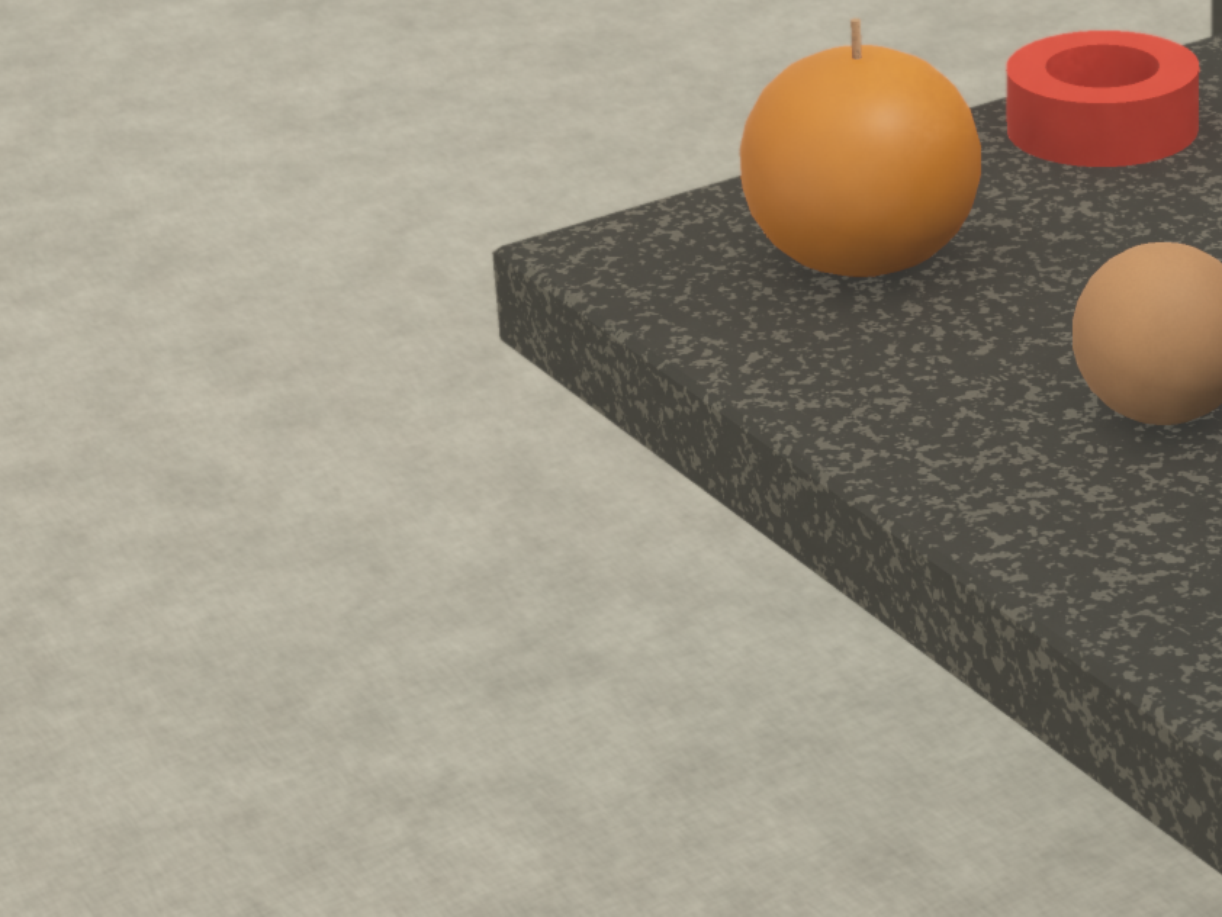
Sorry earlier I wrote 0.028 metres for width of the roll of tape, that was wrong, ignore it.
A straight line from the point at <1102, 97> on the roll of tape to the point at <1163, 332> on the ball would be 0.169 metres long.
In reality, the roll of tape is 0.052 metres wide.
